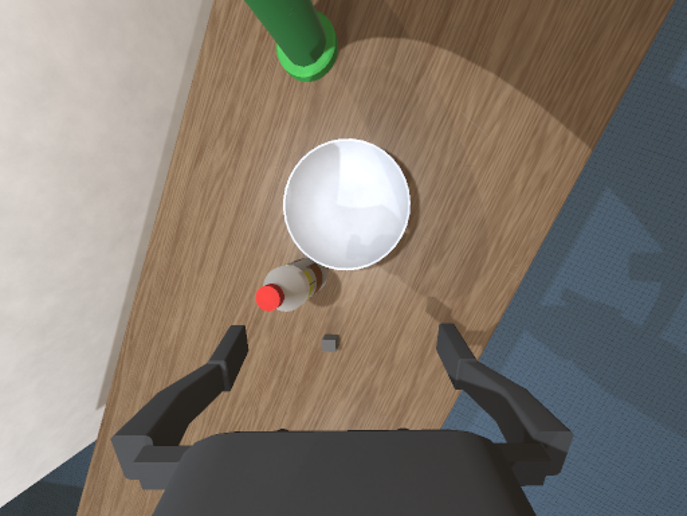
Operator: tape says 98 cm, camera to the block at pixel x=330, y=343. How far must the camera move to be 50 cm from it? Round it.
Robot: 48 cm.
